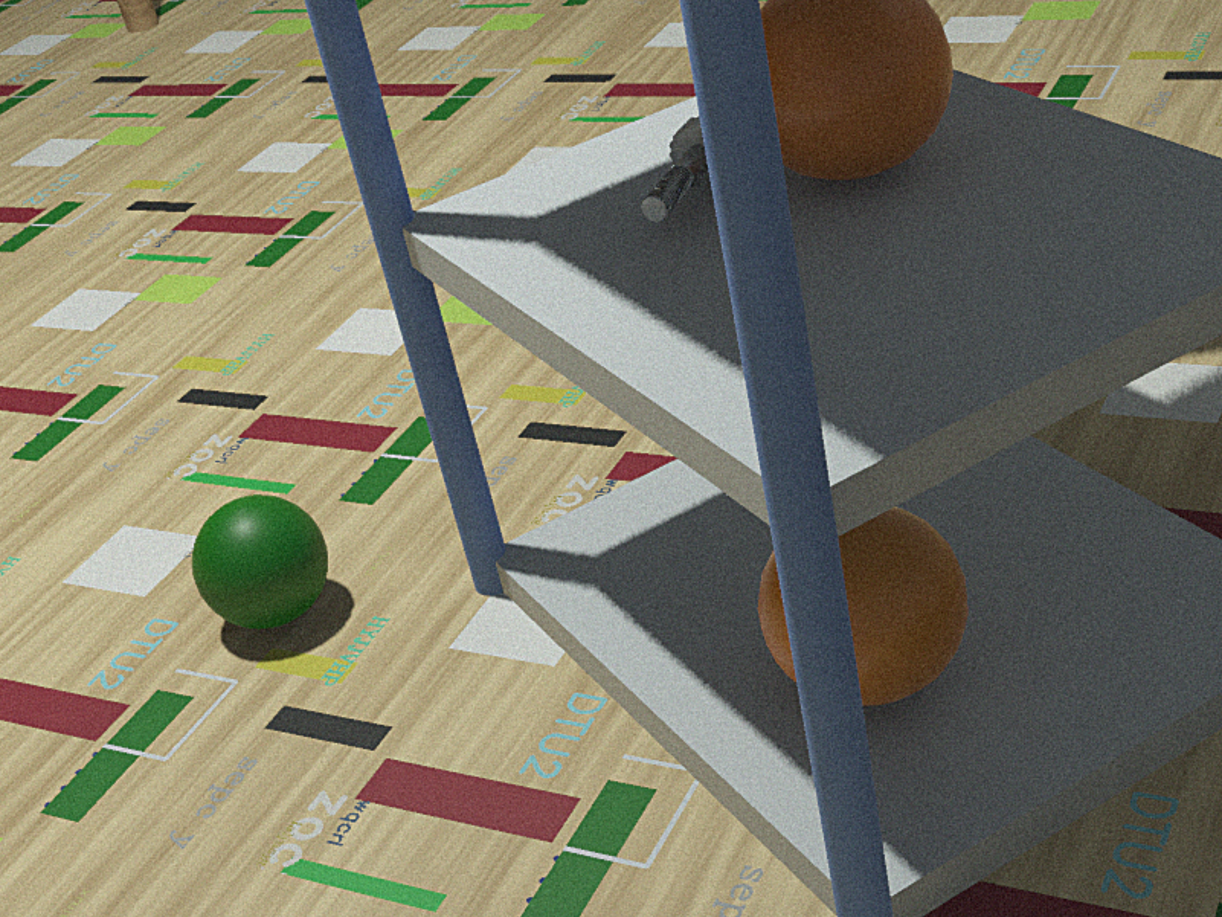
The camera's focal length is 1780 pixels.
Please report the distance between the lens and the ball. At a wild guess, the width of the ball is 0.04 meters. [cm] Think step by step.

True size ≈ 5.5 cm
Edge pixels: (191, 561), (327, 561)
Apparent size = 327 − 191 = 136 px
Distance = focal length × true size ÷ apparent size = 1780 × 5.5 ÷ 136 = 72.0 cm
